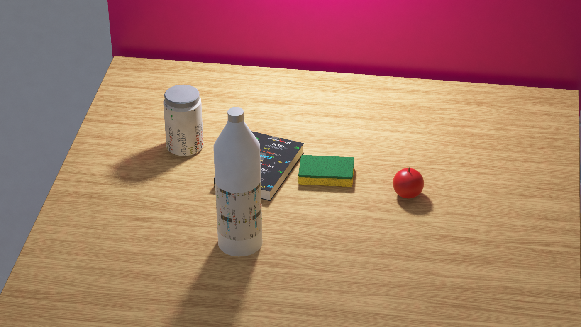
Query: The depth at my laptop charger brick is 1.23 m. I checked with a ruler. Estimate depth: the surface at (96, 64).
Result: Approx. 4.95 m
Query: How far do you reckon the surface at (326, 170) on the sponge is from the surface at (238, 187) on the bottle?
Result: Approx. 0.33 m
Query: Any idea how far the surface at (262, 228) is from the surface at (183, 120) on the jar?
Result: Approx. 0.34 m
